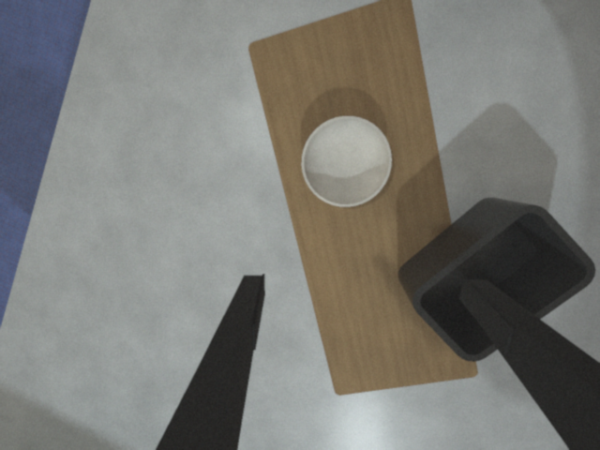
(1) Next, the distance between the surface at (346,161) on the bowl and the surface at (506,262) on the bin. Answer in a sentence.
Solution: Between the surface at (346,161) on the bowl and the surface at (506,262) on the bin, the distance is 24 cm.
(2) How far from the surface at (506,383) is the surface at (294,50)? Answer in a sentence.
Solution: As the crow flies, the surface at (294,50) to the surface at (506,383) is 52 cm.
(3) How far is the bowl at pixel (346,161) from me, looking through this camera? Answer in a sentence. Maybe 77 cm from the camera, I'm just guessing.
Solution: Seen from the camera, the bowl at pixel (346,161) lies at a depth of 40 cm.
